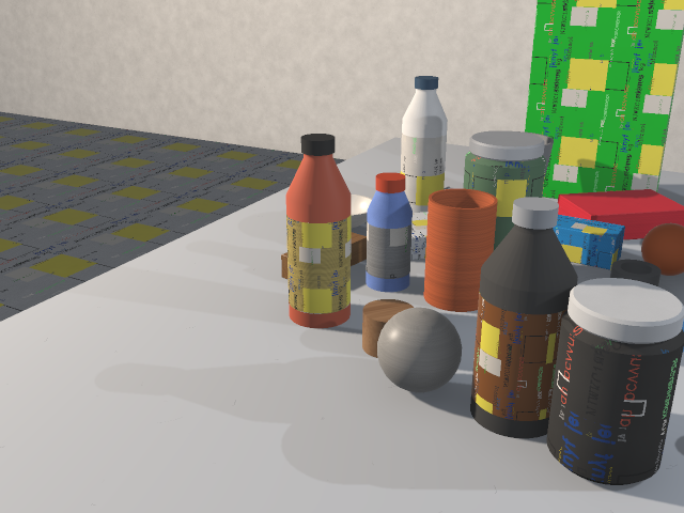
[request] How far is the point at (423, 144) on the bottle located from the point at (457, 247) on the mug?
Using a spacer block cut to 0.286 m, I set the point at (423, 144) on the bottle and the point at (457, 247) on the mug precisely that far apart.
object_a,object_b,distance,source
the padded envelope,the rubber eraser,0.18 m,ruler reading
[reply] 0.286 m
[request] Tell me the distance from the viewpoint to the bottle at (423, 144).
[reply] About 0.958 m
